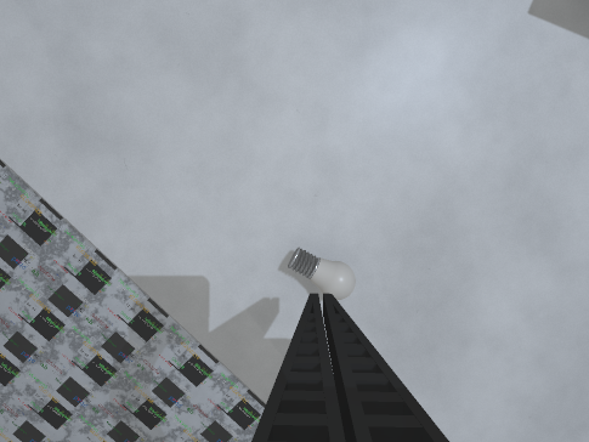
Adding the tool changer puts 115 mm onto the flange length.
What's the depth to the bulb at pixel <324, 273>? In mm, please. about 155 mm
